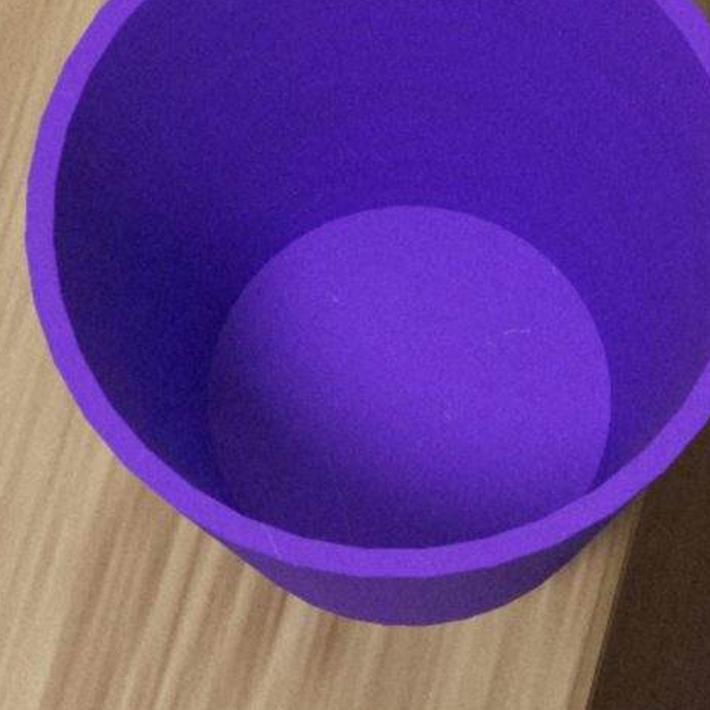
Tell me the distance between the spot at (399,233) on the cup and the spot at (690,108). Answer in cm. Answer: Around 7.4 cm.
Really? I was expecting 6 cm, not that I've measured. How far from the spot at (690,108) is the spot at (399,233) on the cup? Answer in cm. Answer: ~7.4 cm
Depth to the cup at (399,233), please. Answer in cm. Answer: The camera is 53.5 cm from the cup at (399,233).
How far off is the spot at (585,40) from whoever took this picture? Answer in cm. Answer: Its depth is about 48.3 cm.
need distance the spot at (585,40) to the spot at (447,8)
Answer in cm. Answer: About 1.8 cm.
